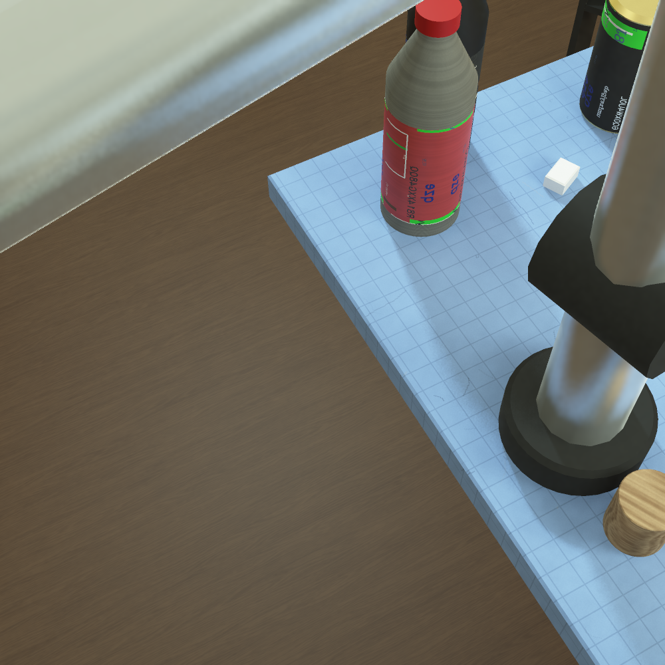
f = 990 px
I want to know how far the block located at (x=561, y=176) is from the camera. Along the camera's viewing axis, the block located at (x=561, y=176) is 80.7 cm out.
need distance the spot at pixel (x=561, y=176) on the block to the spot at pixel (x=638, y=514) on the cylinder The direct distance between the spot at pixel (x=561, y=176) on the block and the spot at pixel (x=638, y=514) on the cylinder works out to 31 cm.
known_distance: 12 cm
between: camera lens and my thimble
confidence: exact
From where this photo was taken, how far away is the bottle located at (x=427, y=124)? The bottle located at (x=427, y=124) is at a depth of 68.8 cm.
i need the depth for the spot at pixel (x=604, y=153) The camera is separated from the spot at pixel (x=604, y=153) by 83.9 cm.
